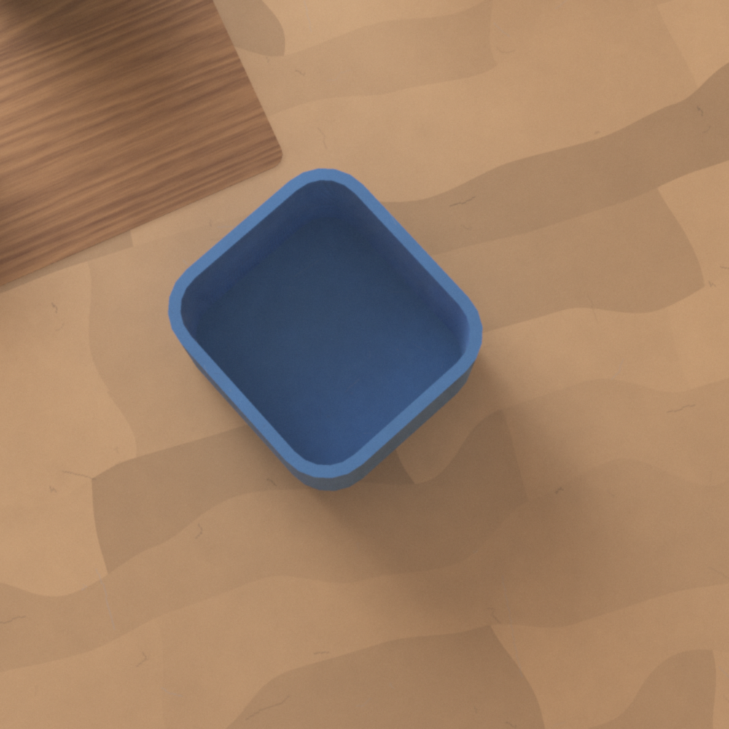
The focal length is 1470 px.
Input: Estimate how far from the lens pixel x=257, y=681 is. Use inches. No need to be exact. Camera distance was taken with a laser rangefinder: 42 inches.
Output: 42 inches
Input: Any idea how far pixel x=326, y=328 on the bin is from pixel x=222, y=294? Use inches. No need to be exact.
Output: 3 inches
